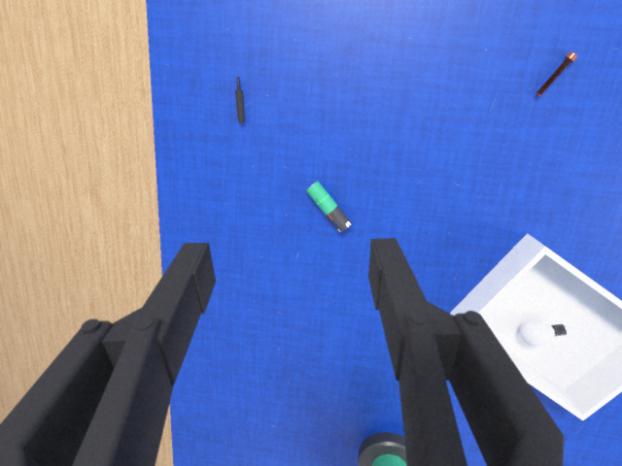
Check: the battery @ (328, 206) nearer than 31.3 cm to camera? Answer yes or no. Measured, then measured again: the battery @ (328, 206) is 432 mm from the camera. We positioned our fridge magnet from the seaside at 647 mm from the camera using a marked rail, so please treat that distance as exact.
No
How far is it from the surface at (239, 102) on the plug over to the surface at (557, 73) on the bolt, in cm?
Around 33.1 cm
